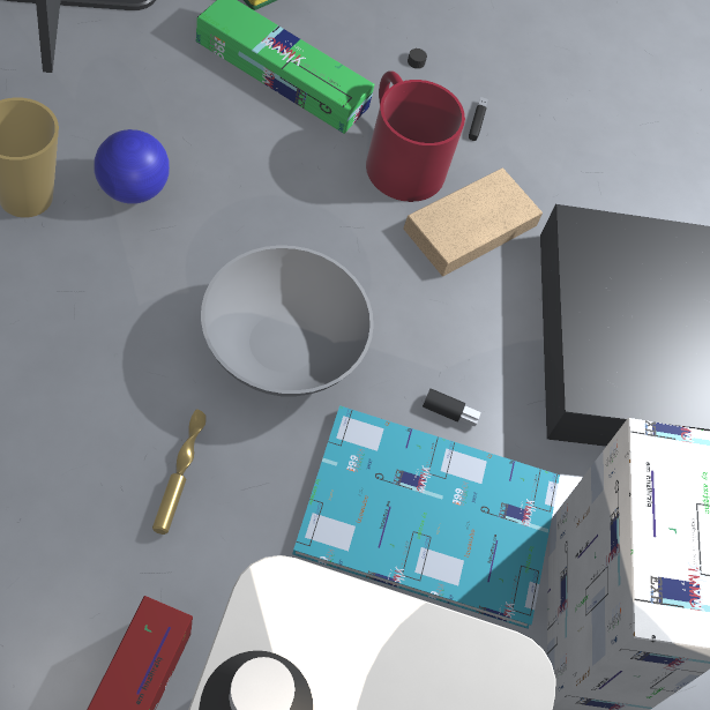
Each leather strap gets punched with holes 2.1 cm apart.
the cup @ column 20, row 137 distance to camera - 104 cm.
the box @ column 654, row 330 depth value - 103.8 cm.
